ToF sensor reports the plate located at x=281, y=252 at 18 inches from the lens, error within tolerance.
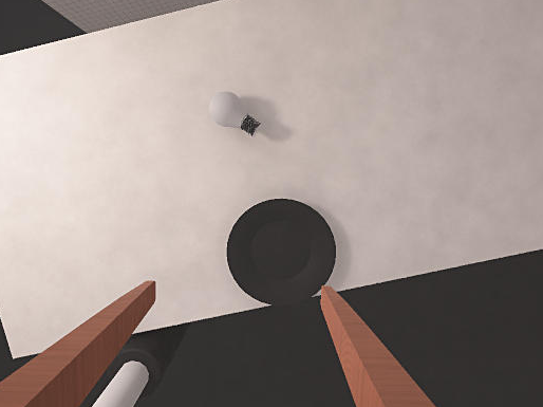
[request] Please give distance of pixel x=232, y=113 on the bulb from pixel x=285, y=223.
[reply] 7.5 inches
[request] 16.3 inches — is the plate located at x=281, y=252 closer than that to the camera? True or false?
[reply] false
